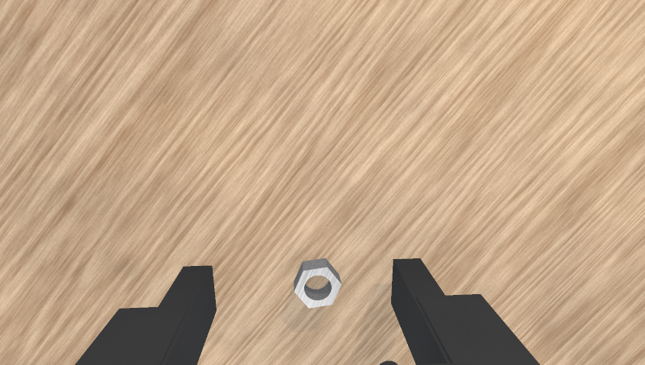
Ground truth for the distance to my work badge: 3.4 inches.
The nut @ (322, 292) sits 5.8 inches from the camera.
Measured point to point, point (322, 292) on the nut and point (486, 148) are 3.4 inches apart.
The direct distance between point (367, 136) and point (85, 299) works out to 5 inches.
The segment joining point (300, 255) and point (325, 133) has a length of 1.9 inches.
